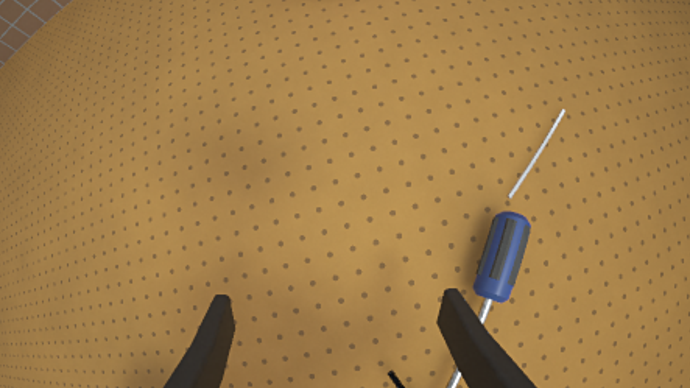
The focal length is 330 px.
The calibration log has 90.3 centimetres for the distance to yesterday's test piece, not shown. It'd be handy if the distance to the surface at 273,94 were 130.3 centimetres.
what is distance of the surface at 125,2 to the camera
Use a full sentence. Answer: The camera sees the surface at 125,2 at a depth of 28.2 centimetres.
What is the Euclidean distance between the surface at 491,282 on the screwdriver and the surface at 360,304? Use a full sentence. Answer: As the crow flies, the surface at 491,282 on the screwdriver to the surface at 360,304 is 7.2 centimetres.
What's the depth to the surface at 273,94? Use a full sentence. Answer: Measured from the camera, the surface at 273,94 is 21.7 centimetres away.
